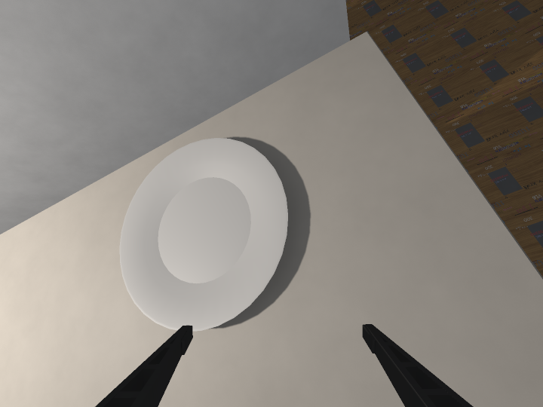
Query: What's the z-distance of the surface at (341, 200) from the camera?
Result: 30.8 centimetres
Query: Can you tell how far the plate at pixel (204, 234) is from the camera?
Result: 35.4 centimetres
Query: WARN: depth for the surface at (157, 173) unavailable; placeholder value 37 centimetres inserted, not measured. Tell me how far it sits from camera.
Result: 39.9 centimetres
